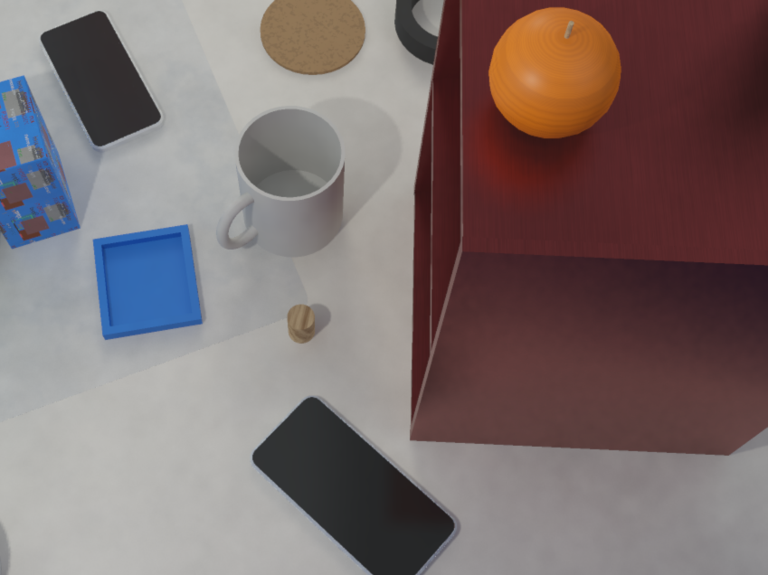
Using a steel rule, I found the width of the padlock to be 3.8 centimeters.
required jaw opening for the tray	8.2 centimeters
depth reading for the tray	88.6 centimeters
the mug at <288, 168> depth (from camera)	92.8 centimeters
